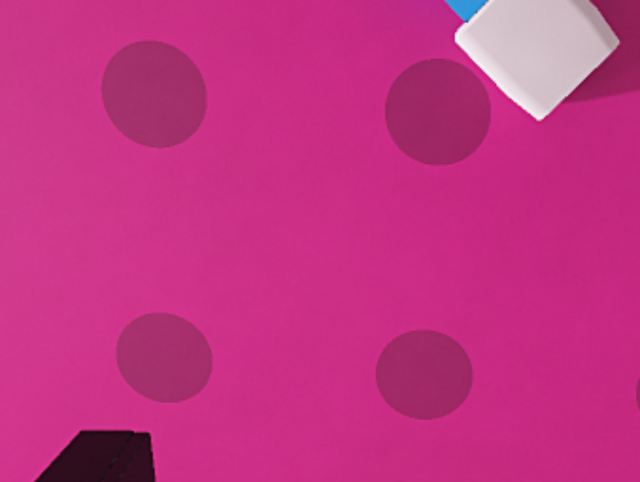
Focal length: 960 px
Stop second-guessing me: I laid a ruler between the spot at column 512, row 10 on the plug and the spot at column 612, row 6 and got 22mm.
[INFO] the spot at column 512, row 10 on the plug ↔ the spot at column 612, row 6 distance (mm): 22
